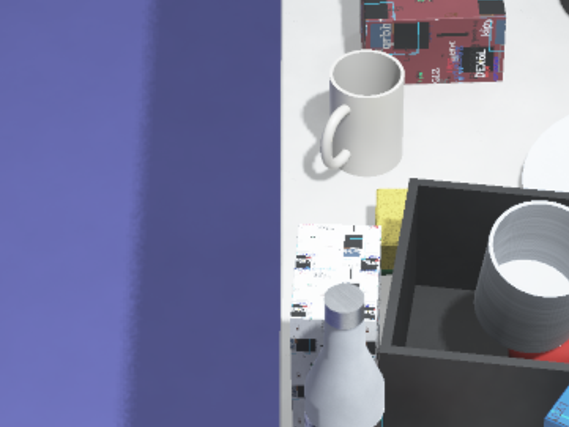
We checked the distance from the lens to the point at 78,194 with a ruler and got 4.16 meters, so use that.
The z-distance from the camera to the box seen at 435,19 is 2.85 meters.
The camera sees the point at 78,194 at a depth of 4.16 meters.
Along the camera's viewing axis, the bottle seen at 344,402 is 2.28 meters out.
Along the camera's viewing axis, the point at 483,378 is 2.38 meters out.
